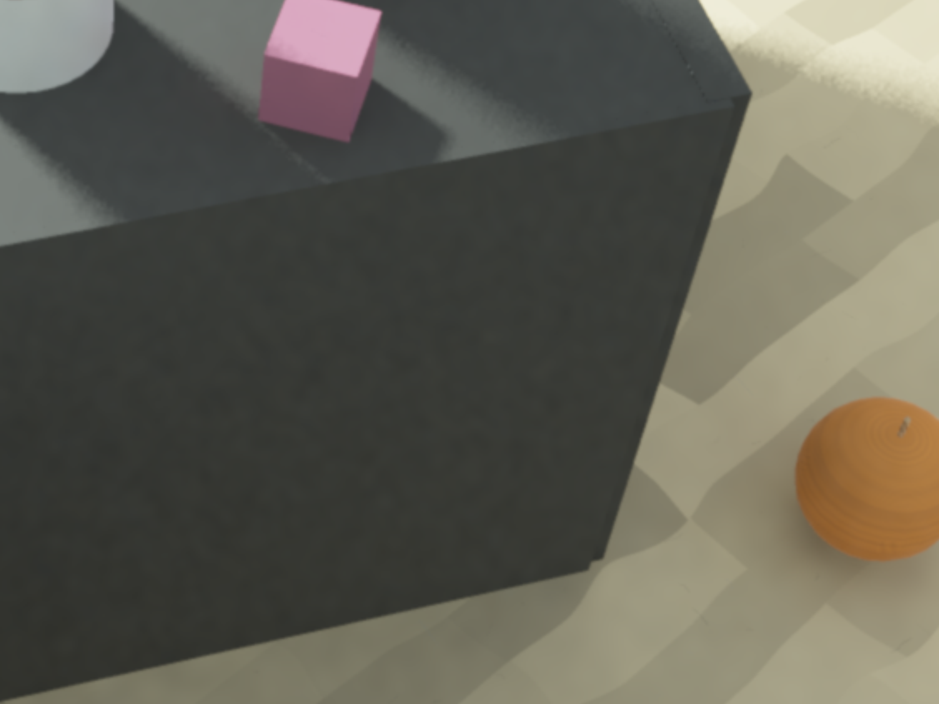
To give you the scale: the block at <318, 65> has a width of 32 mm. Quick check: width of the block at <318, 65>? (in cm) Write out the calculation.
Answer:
True span ~ 3.2 cm (from the question)
Answer: 3.2 cm
